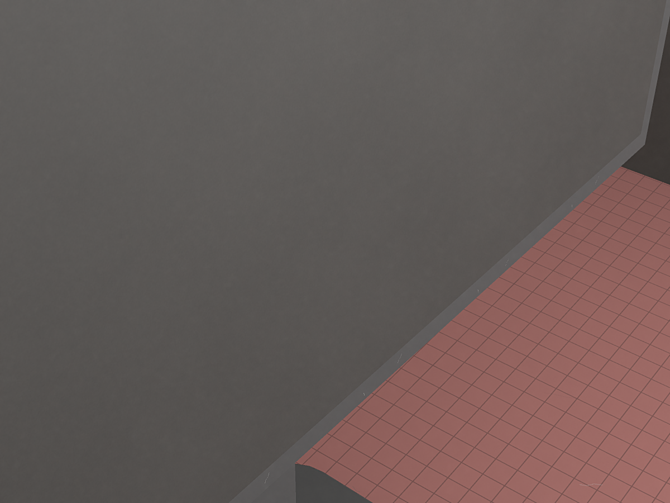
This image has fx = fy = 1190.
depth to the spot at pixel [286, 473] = 45.5 centimeters
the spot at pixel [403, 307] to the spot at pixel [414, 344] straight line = 2.8 centimeters
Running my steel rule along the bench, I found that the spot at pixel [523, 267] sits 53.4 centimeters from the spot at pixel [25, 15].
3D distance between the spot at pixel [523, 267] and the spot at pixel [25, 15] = 53.4 centimeters
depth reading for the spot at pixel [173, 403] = 35.7 centimeters
